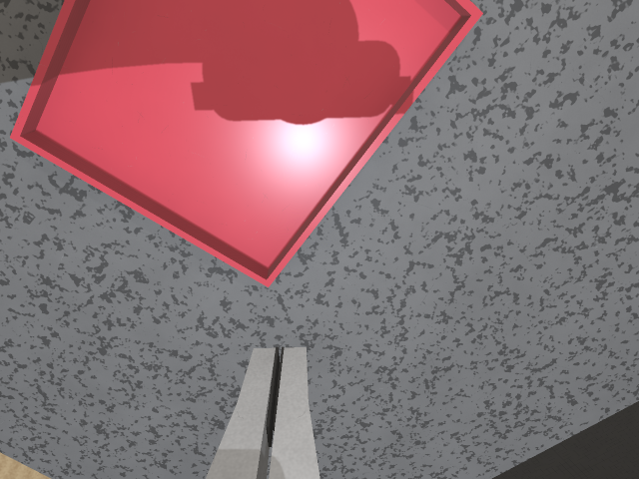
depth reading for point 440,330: 0.363 m
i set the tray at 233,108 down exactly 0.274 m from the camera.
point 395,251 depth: 0.328 m
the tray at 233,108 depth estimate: 0.274 m
